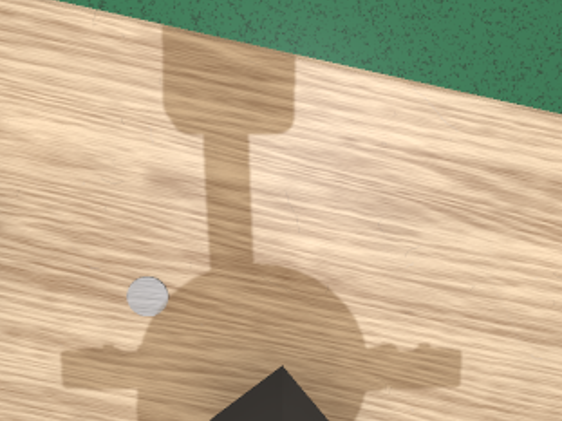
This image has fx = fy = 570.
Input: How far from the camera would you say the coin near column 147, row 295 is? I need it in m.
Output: 0.262
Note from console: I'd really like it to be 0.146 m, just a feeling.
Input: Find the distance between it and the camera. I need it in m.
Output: 0.262
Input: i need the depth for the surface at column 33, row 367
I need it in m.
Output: 0.269
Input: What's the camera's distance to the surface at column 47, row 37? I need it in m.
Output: 0.246
